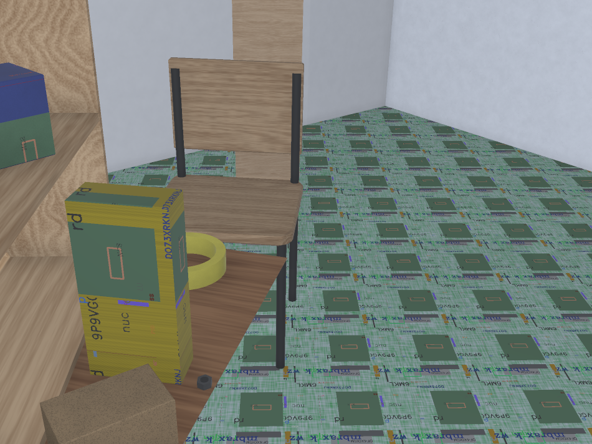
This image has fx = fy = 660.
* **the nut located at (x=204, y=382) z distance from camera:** 0.603 metres
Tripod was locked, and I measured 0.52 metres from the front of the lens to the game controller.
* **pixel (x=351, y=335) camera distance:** 2.208 metres
